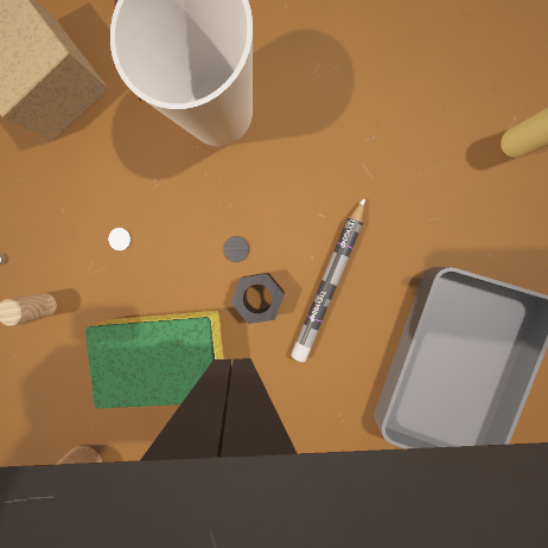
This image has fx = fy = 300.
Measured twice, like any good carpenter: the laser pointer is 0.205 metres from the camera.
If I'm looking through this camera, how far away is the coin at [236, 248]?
About 0.261 metres
